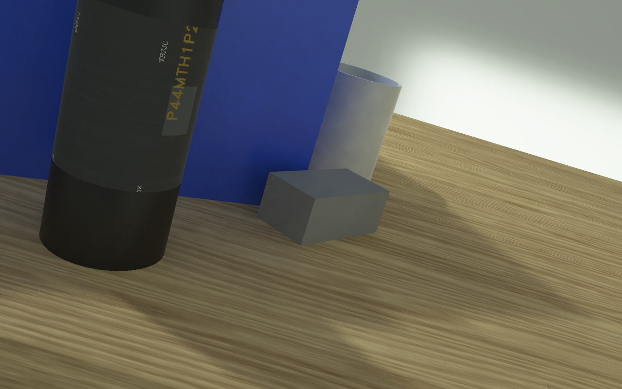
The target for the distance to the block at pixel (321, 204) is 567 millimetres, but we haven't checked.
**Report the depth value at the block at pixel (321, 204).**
375 millimetres

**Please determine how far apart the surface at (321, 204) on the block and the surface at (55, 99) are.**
160 millimetres

